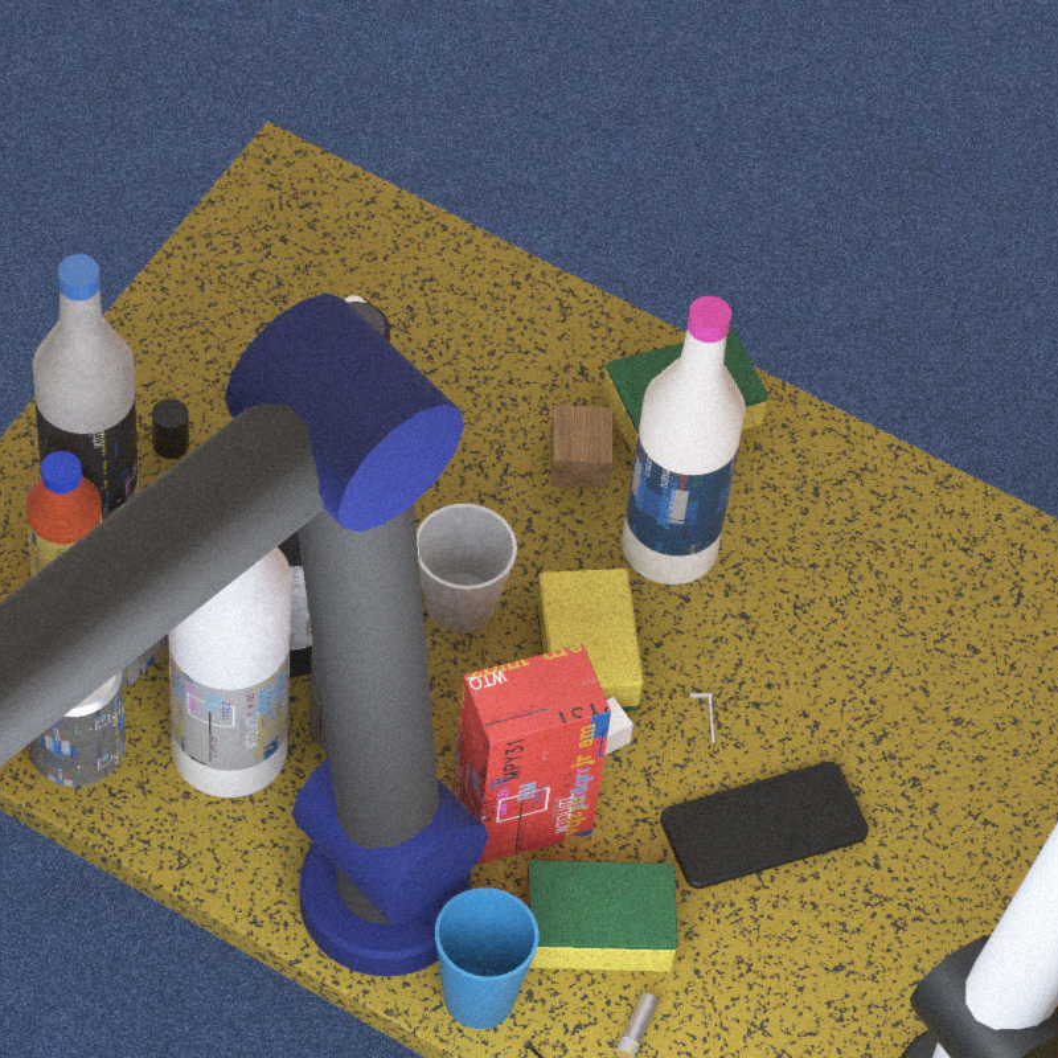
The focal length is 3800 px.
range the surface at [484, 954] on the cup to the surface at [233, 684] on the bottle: 1ft
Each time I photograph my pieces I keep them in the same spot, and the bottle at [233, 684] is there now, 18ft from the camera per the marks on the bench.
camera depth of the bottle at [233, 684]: 18ft
